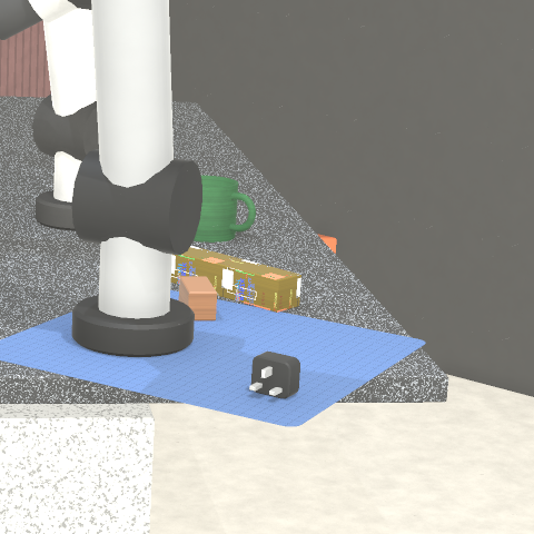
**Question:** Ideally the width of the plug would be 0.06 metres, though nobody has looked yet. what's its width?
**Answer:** About 0.05 metres.

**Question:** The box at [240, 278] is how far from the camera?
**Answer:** About 1.86 metres.

